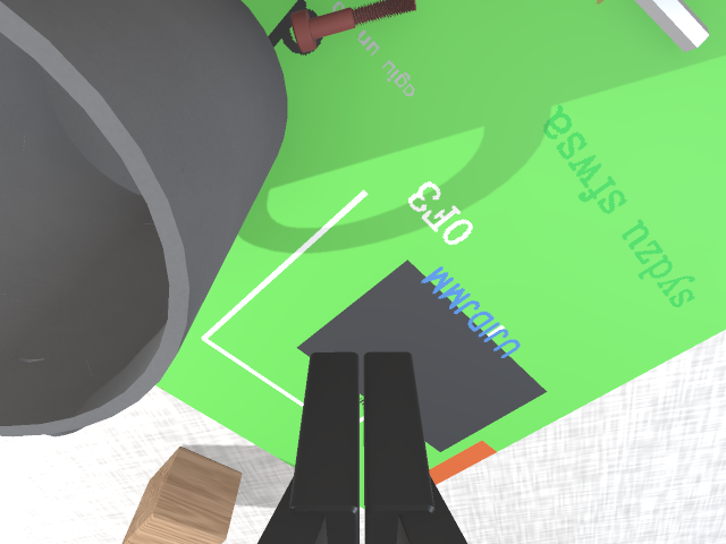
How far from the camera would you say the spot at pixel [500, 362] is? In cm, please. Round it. 22 cm
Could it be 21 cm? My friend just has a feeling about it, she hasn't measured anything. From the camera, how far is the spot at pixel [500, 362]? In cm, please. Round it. 22 cm
